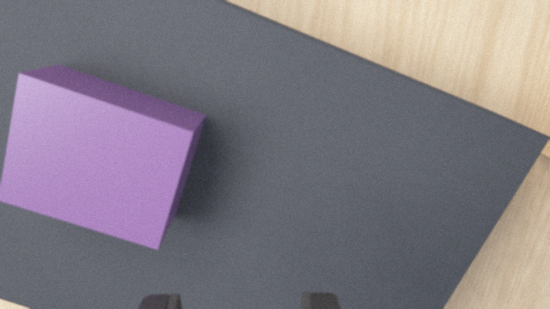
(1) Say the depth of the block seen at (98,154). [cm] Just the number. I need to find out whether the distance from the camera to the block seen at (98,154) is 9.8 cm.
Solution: 12.4
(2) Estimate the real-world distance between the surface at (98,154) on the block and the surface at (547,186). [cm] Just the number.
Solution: 19
